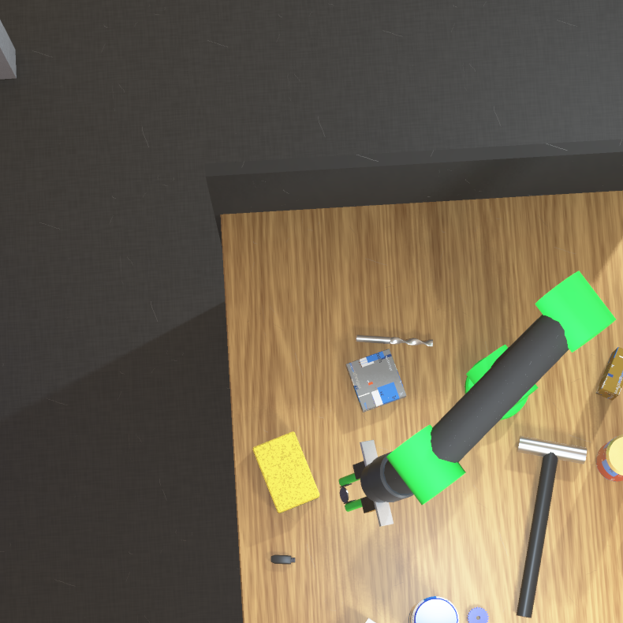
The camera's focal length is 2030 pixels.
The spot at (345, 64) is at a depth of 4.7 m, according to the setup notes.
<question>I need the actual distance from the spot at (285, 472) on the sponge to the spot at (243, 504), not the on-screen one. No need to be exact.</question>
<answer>It comes to 0.1 m.</answer>
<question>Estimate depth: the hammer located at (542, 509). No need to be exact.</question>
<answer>3.5 m.</answer>
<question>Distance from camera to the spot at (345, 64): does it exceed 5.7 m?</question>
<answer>no</answer>
